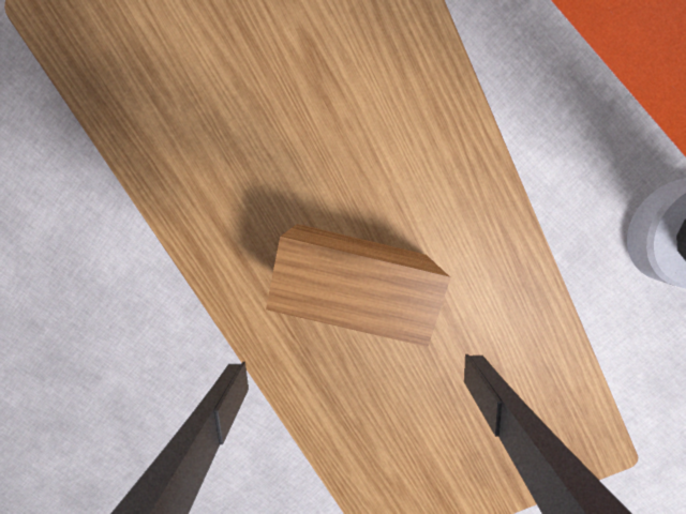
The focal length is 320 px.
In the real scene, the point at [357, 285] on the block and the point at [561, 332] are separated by 212 millimetres, point to point.
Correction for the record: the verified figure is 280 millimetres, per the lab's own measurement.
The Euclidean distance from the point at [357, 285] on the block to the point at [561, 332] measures 280 millimetres.
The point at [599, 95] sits 337 millimetres from the camera.
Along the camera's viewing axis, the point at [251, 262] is 382 millimetres out.
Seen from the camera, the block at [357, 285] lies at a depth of 287 millimetres.
